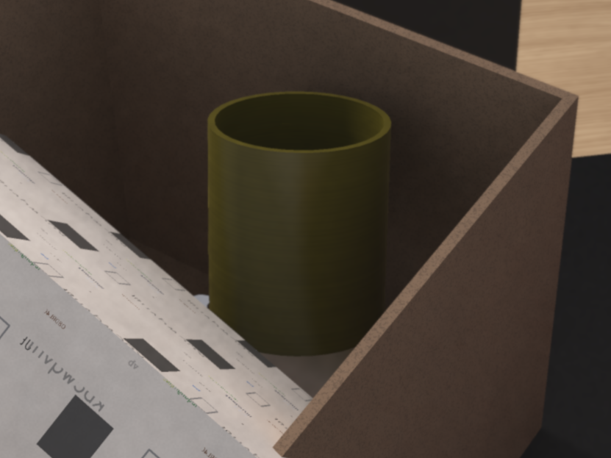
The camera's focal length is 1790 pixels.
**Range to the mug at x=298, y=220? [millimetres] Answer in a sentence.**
The camera sees the mug at x=298, y=220 at a depth of 743 mm.

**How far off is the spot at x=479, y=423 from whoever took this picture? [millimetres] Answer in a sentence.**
The spot at x=479, y=423 sits 805 mm from the camera.

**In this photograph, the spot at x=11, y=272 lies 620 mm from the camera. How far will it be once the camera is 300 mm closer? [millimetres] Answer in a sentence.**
That would be 320 mm.

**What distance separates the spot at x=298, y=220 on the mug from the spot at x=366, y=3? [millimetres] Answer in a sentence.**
The spot at x=298, y=220 on the mug and the spot at x=366, y=3 are 631 mm apart.

